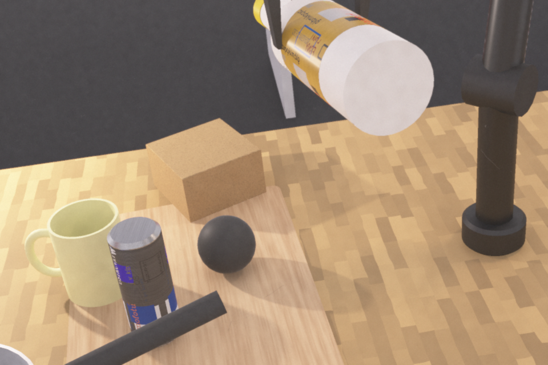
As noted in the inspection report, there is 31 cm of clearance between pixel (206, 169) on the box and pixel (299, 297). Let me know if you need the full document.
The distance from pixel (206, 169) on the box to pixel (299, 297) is 31 cm.
